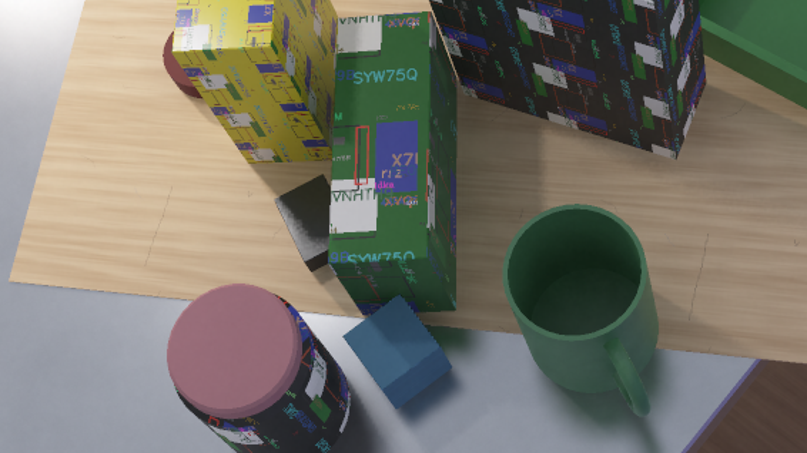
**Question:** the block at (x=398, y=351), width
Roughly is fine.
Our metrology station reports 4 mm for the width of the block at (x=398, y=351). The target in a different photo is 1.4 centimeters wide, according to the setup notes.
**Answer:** It looks closer to 4 centimeters, so I'd double-check that 4 mm.

